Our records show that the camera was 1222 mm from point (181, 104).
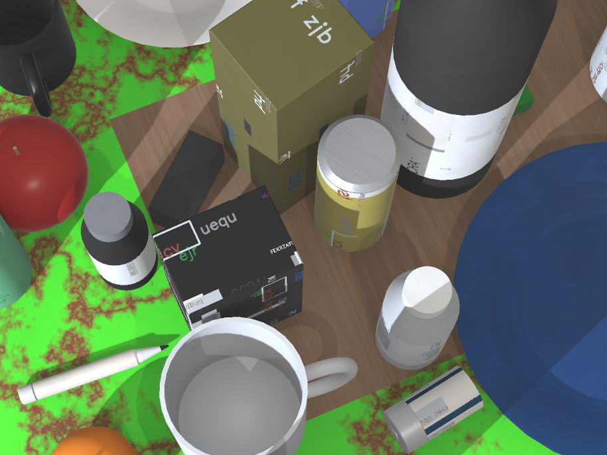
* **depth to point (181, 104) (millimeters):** 1222
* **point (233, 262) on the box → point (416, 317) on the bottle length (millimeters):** 153
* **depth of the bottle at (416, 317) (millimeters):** 1016
